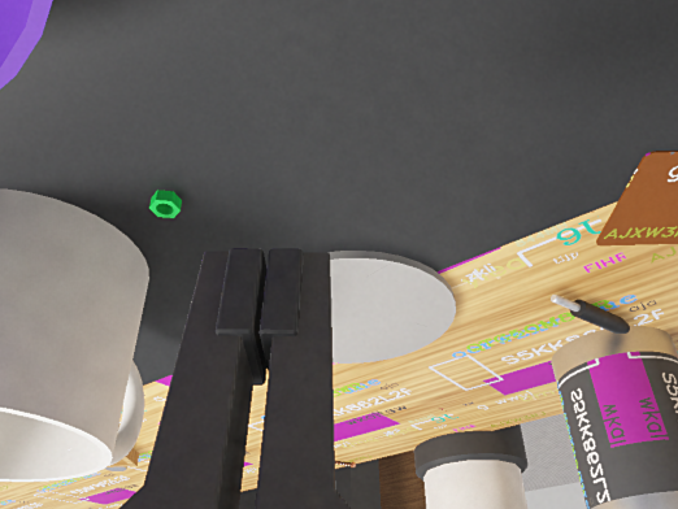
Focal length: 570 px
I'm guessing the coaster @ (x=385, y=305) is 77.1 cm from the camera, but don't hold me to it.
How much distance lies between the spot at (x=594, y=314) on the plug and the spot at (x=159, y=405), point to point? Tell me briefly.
About 27.7 cm, straight-line.
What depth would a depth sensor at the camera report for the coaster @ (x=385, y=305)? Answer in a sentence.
That's 27.4 cm.
